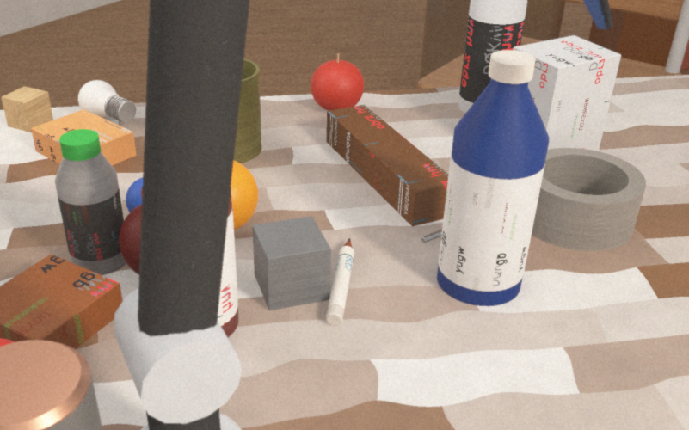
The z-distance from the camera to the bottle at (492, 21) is 87 cm.
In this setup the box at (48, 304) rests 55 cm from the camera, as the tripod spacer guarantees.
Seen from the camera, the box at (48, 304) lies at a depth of 55 cm.
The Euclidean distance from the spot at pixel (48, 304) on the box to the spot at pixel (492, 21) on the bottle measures 56 cm.
